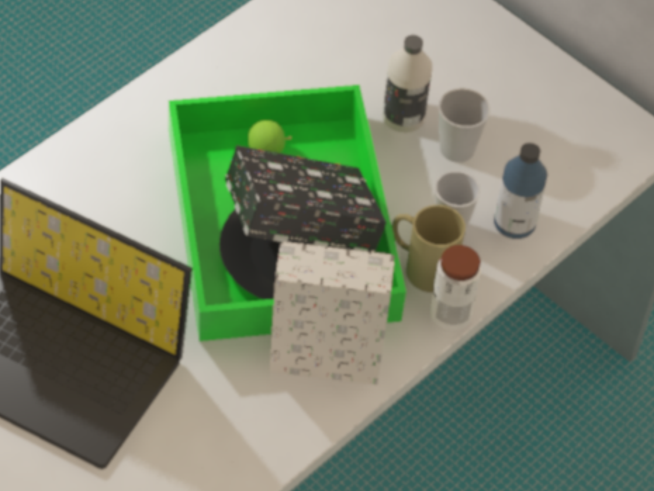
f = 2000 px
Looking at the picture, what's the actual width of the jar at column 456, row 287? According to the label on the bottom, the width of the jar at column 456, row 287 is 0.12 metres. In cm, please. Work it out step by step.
Physical size ≈ 12.0 cm, as given
No estimate is needed, so the answer is 12.0 cm.
